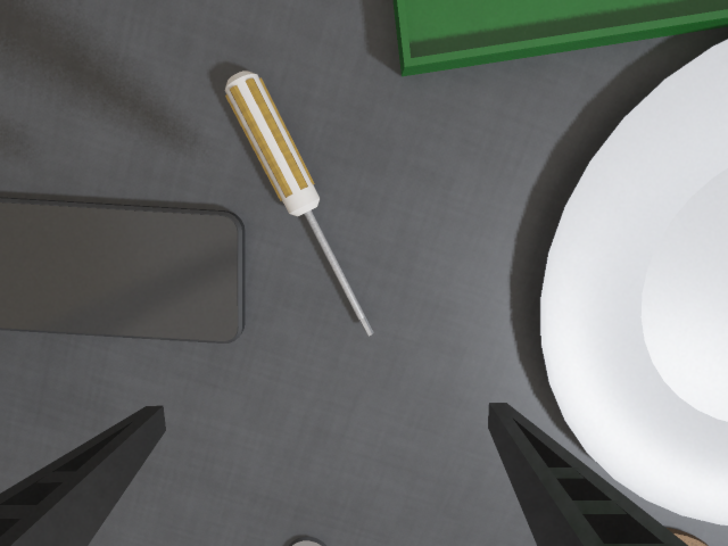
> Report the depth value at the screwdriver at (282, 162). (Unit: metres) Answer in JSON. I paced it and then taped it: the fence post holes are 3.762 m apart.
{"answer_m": 0.2}
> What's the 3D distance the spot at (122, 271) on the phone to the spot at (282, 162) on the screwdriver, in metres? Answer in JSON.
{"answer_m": 0.099}
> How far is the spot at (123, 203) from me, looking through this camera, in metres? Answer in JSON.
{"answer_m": 0.222}
